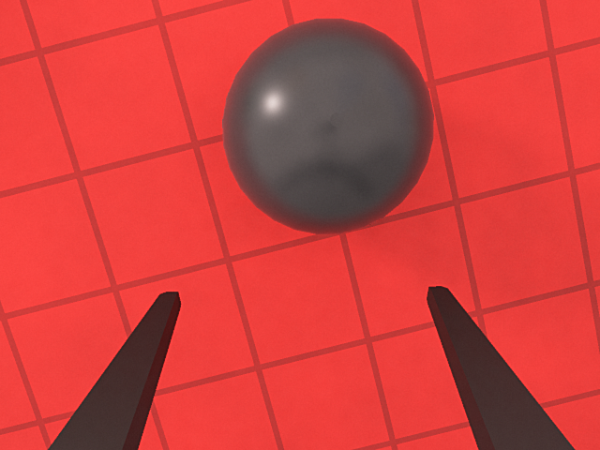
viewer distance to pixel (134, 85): 169 millimeters.
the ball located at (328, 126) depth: 107 millimeters.
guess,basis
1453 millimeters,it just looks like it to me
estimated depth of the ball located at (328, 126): 107 millimeters.
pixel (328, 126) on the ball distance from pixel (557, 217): 125 millimeters.
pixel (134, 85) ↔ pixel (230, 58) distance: 39 millimeters.
